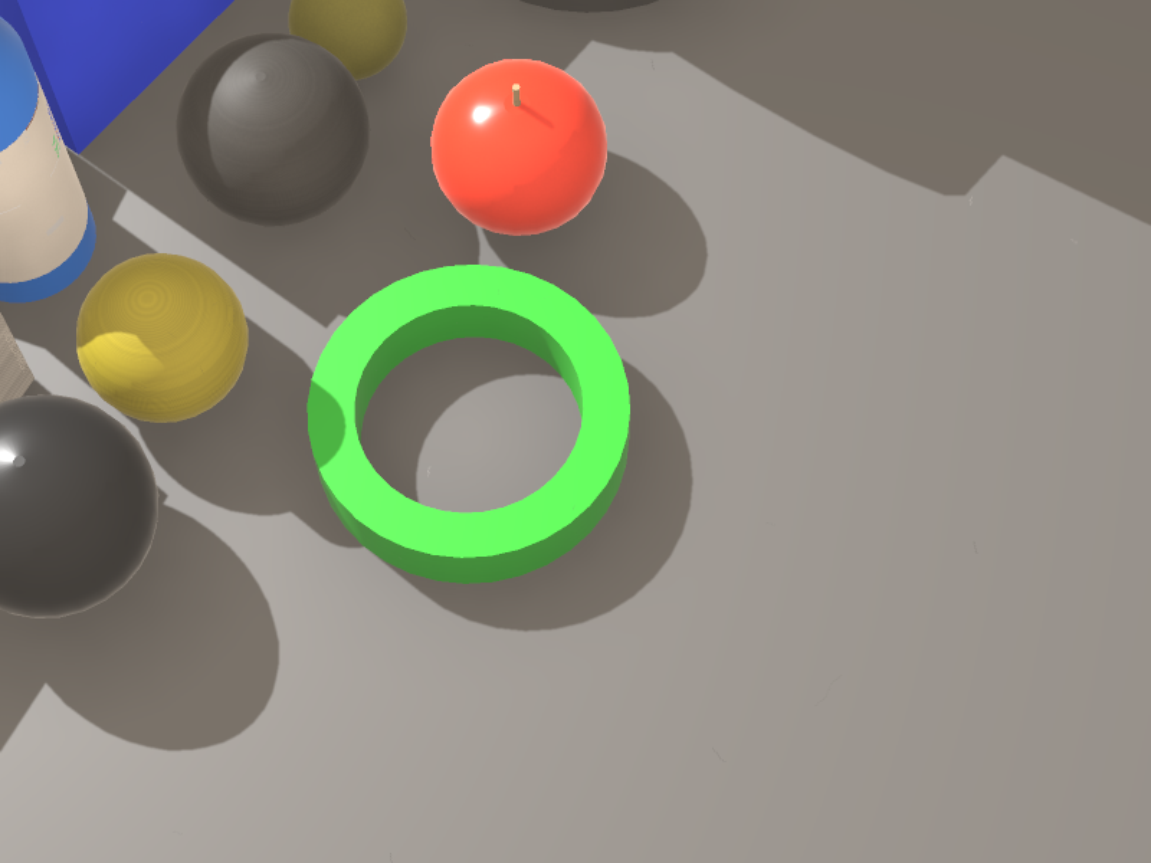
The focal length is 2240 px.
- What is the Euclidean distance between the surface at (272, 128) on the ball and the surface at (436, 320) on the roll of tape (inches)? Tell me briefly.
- Estimated: 3.3 inches.
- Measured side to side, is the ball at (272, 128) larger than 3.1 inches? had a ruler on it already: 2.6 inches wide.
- No.
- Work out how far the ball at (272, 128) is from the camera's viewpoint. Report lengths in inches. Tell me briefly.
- Depth: 29.8 inches.
